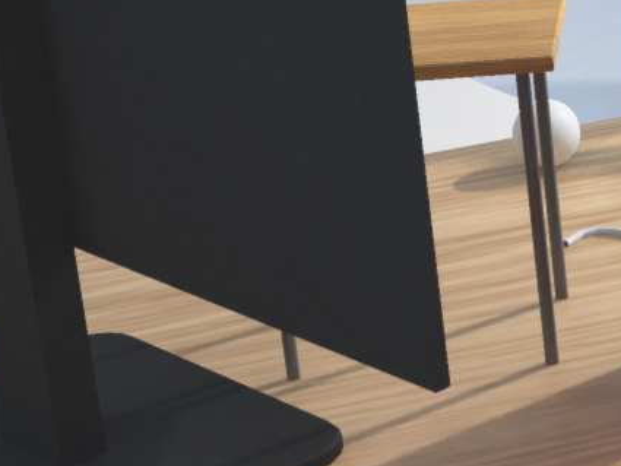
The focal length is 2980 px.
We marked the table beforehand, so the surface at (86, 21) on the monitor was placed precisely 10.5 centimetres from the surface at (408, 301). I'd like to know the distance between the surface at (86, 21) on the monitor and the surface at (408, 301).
10.5 centimetres
